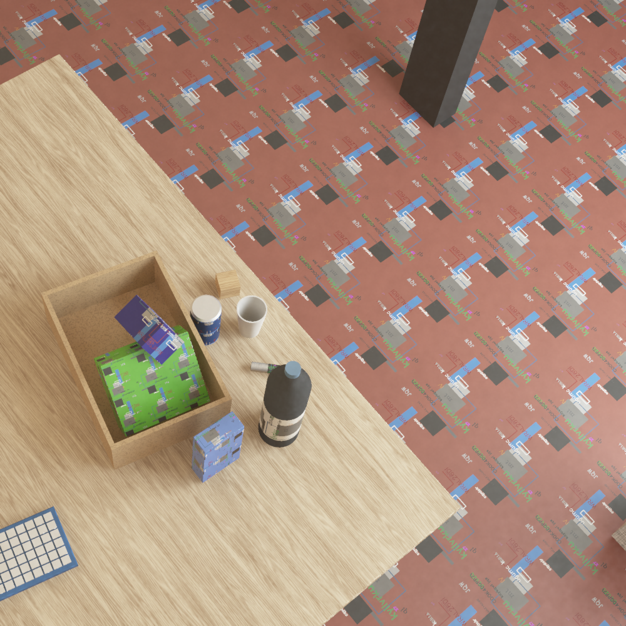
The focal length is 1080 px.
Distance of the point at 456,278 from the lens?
Around 324 centimeters.
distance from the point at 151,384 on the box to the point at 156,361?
~5 centimeters
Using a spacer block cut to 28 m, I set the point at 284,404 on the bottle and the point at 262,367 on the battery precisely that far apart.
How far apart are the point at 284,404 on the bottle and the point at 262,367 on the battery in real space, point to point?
About 28 centimeters, going by the photo. Is 28 m a typo?
